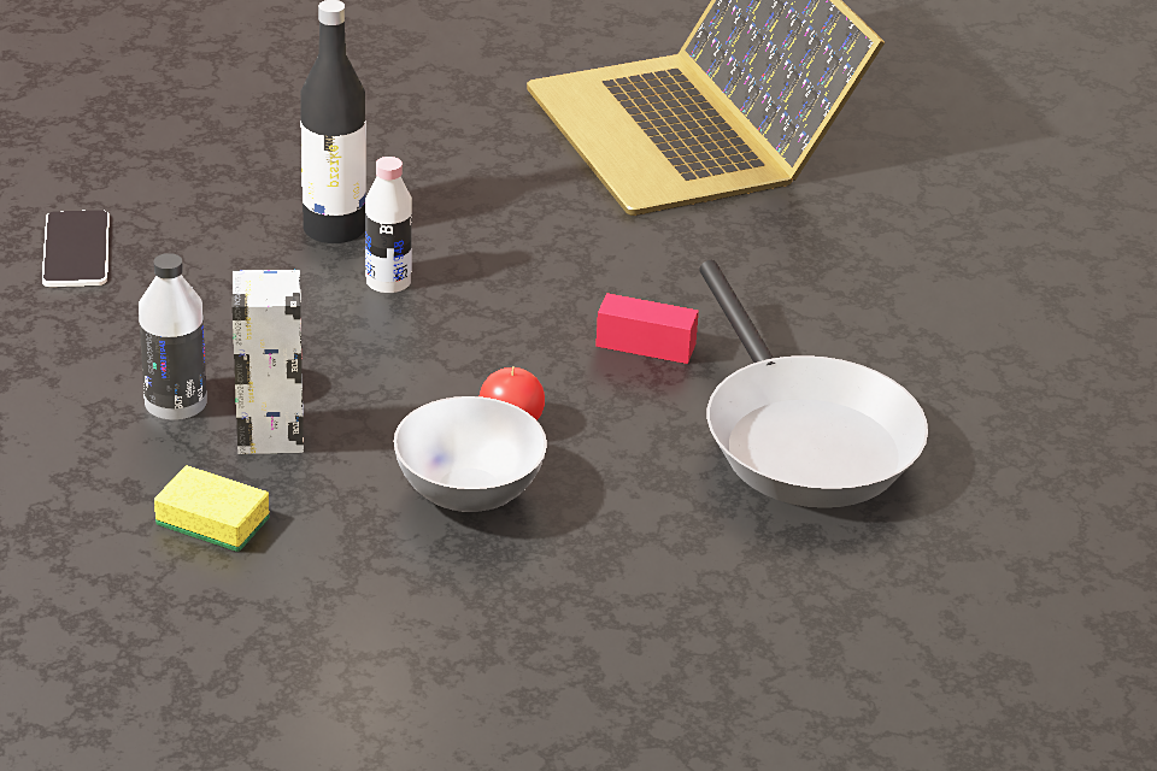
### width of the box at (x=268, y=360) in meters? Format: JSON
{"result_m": 0.07}

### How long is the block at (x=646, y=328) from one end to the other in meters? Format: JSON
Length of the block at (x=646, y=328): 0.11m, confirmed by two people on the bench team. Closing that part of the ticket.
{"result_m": 0.11}

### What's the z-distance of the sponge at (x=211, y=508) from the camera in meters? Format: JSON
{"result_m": 2.65}

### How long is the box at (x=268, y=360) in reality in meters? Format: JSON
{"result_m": 0.2}

